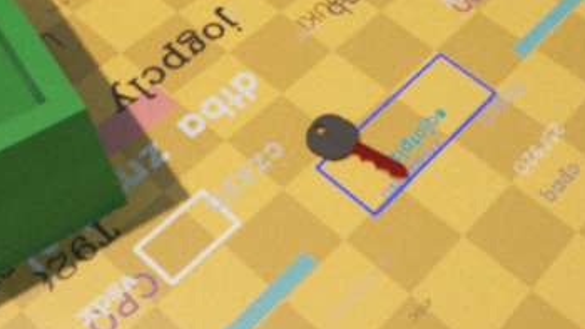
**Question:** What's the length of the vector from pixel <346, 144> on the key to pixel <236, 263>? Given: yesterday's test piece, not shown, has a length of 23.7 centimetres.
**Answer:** 6 centimetres

